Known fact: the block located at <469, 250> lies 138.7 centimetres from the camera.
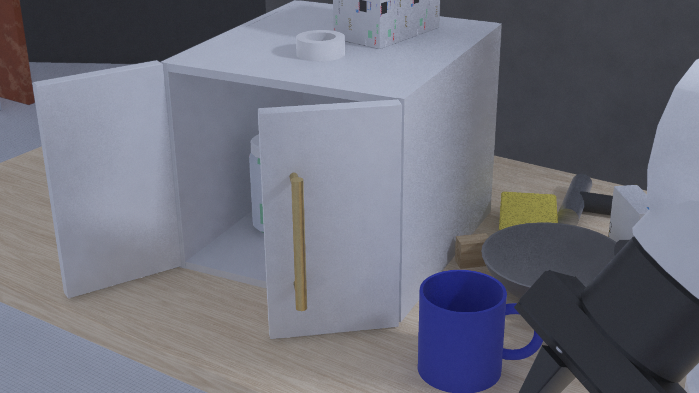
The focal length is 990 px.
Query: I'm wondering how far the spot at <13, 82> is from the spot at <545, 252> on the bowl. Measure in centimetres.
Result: 417
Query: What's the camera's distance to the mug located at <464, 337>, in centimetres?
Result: 109.9
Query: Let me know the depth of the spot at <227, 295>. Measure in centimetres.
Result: 133.5
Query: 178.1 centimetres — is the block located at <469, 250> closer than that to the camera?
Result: Yes
